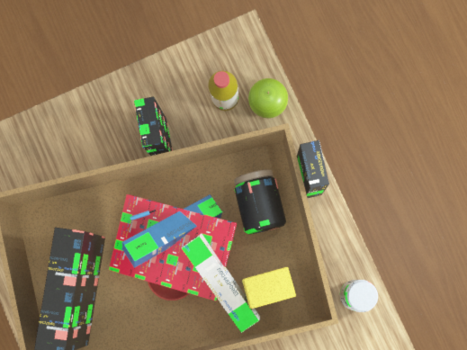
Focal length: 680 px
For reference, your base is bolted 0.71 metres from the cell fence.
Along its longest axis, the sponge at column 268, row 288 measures 0.09 metres.
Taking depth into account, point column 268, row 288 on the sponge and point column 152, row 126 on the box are 0.38 metres apart.
